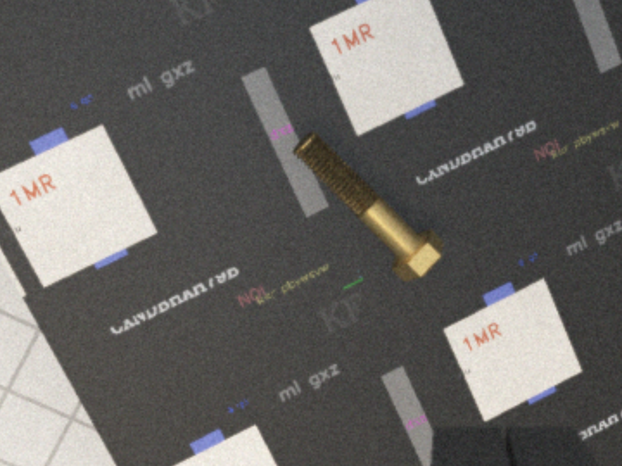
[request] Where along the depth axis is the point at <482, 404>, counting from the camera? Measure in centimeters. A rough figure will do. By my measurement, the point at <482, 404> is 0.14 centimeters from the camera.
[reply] Roughly 22 centimeters. The 0.14 centimeters figure must have the wrong number or unit.
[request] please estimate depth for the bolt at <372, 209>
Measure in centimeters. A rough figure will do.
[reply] 21 centimeters.
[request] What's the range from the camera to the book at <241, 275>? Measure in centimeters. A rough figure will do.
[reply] 21 centimeters.
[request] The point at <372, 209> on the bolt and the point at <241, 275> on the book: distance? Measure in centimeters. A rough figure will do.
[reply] 3 centimeters.
